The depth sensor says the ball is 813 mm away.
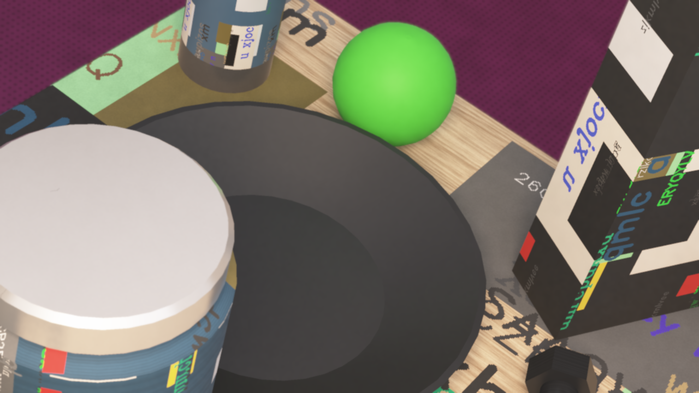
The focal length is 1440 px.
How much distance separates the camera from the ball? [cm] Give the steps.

Depth = 81.3 cm, as given
There's nothing to calculate: the depth is 81.3 cm.
